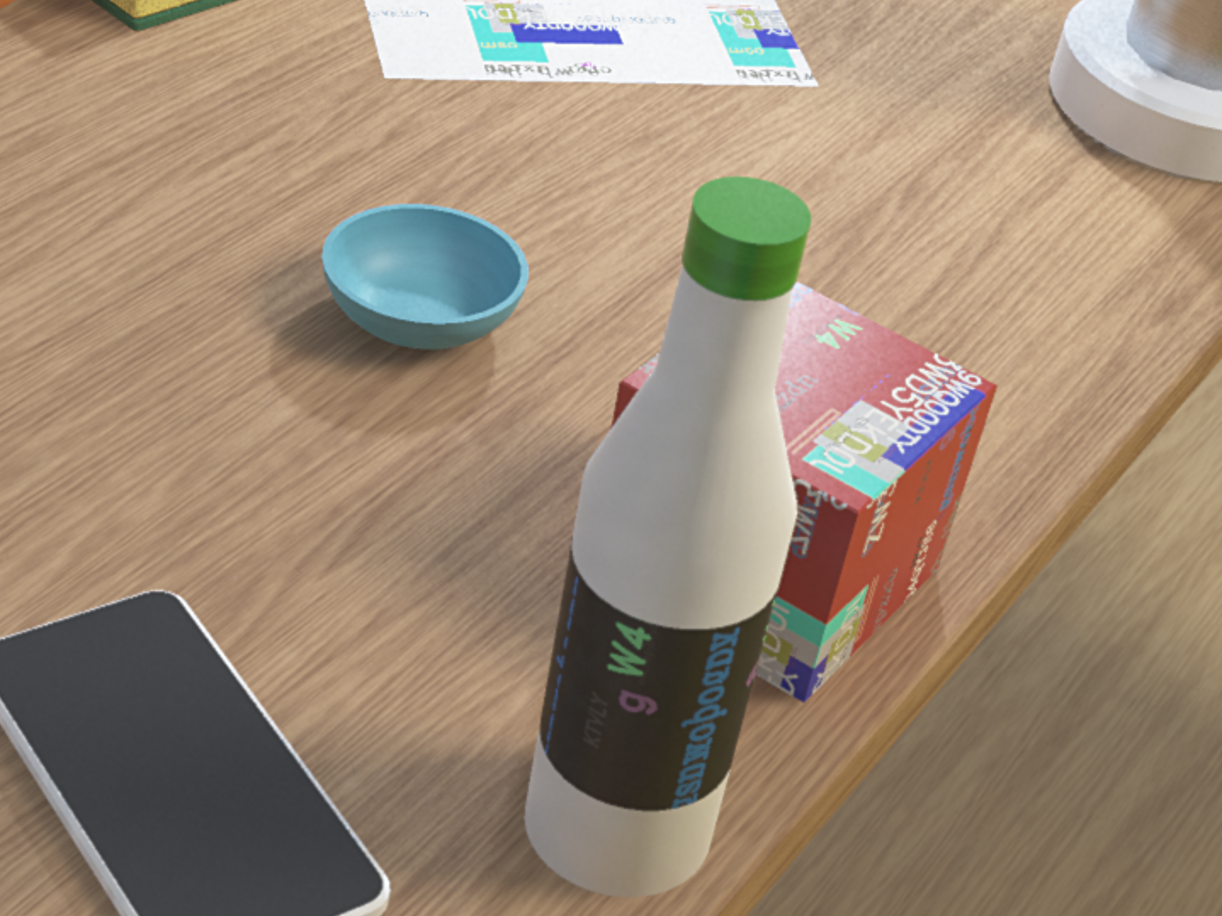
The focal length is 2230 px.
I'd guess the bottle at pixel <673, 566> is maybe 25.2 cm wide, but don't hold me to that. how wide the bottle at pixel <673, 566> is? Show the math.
Distance from the camera ≈ 60.9 cm
Endpoints: (577, 510), (784, 562)
Span in pixels = √((784 - 577)² + (562 - 510)²) = 213 px
True span = distance from the camera · span in pixels / focal length = 60.9 · 213 / 2230 = 5.8 cm
